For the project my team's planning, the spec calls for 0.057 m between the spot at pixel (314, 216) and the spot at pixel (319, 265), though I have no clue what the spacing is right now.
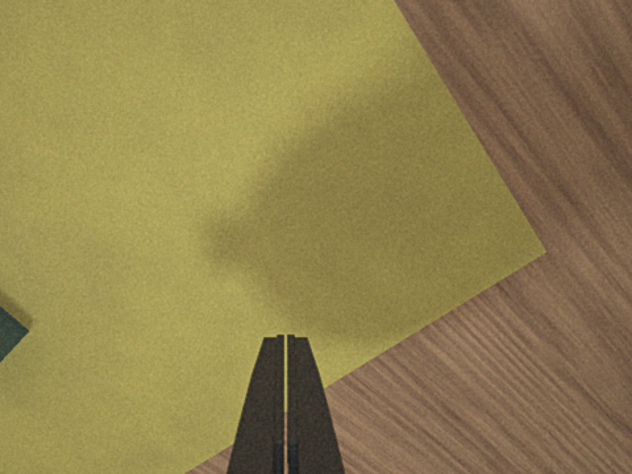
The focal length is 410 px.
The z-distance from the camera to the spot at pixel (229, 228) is 0.139 m.
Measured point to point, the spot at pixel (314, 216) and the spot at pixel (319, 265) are 0.019 m apart.
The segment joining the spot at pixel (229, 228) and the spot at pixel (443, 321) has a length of 0.09 m.
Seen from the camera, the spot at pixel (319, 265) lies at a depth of 0.147 m.
